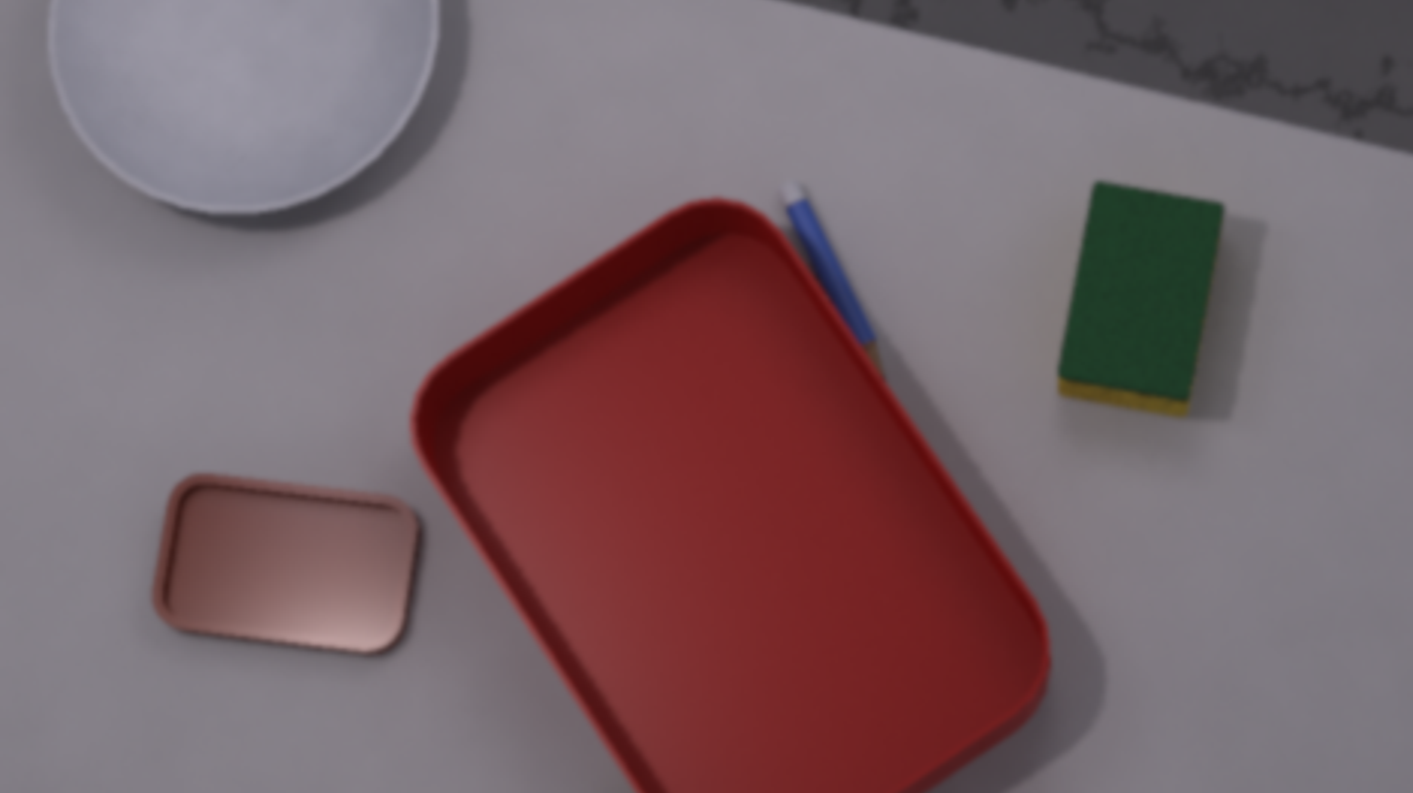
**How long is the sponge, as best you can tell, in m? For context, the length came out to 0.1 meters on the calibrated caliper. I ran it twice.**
It's 0.1 meters long.

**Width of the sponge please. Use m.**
0.06 meters wide.

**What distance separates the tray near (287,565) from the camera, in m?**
1.73 meters from the camera.

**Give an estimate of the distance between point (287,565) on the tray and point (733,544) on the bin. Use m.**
I get 0.21 meters.

